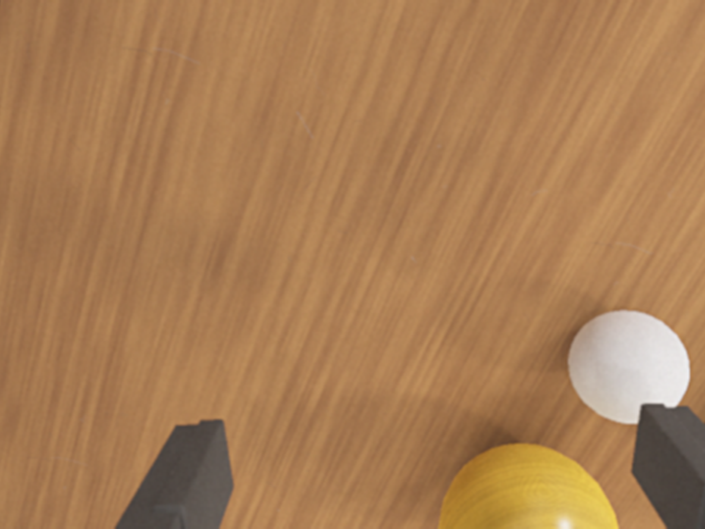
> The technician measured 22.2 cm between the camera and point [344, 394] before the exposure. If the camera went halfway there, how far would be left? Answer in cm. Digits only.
11.1
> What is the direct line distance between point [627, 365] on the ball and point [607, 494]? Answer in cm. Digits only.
9.7
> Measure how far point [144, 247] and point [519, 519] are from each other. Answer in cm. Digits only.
16.1
